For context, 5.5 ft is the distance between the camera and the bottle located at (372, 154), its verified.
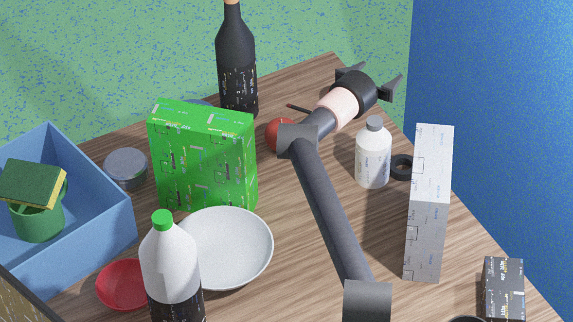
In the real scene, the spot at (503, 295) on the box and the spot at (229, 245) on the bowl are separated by 1.4 ft, point to point.
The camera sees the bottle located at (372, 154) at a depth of 5.5 ft.
